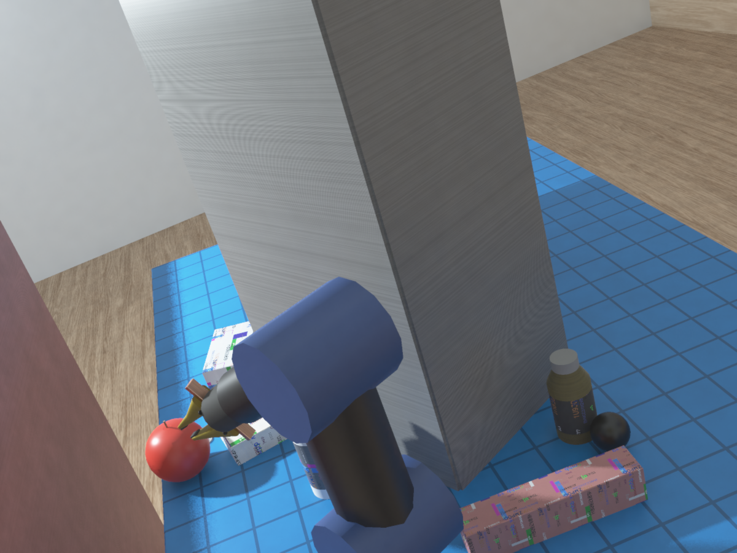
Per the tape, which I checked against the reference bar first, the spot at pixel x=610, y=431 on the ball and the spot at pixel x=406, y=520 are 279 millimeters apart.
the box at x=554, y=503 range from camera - 663 millimeters
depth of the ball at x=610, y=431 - 726 millimeters
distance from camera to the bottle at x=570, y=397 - 739 millimeters
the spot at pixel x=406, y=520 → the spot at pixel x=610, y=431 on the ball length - 279 millimeters
